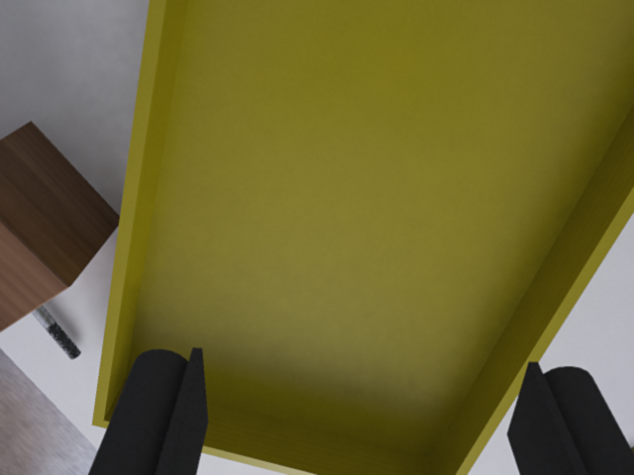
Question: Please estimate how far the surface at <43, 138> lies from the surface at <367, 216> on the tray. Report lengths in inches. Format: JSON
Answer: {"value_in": 5.2}

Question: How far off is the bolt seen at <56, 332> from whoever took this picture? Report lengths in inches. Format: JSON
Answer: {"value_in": 10.8}

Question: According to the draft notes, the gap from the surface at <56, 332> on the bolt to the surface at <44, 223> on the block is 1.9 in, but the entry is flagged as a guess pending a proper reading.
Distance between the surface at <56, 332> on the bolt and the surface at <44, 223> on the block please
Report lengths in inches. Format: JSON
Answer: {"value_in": 3.4}

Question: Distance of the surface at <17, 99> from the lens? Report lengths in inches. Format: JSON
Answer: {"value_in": 8.9}

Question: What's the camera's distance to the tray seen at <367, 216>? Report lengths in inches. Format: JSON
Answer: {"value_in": 9.3}

